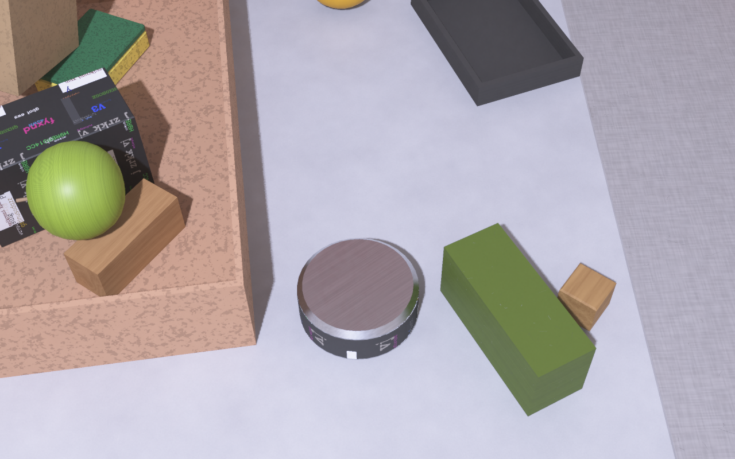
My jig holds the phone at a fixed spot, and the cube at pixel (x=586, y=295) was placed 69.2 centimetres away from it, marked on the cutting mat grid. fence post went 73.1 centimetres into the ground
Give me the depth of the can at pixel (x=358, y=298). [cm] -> 68.6
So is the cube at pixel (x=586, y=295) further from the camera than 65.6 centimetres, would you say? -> Yes.
